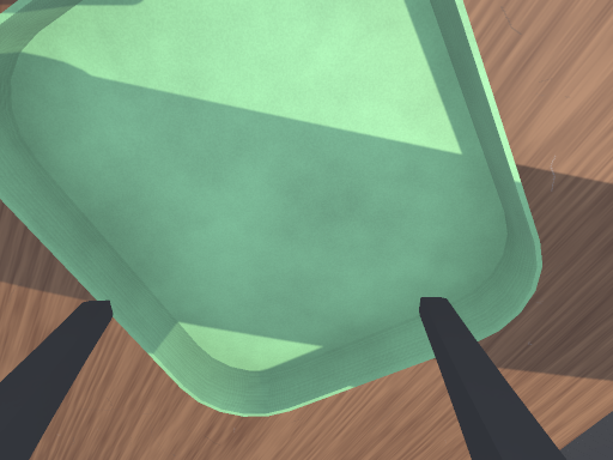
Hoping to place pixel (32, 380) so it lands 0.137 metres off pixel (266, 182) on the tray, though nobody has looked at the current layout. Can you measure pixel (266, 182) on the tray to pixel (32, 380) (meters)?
0.118 metres
